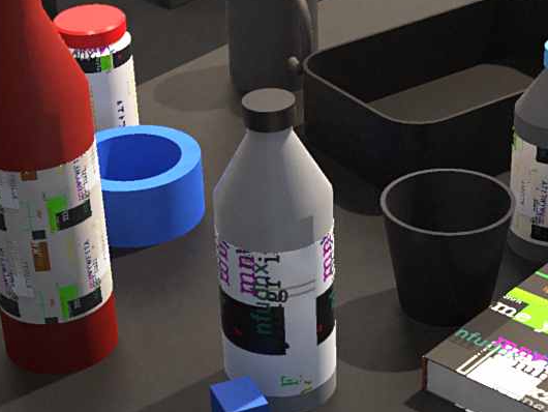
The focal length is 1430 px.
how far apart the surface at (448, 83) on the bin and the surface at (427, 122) about 206 mm
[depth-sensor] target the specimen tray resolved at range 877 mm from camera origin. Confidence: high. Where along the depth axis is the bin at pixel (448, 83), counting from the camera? about 1262 mm
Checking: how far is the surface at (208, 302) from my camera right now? about 985 mm
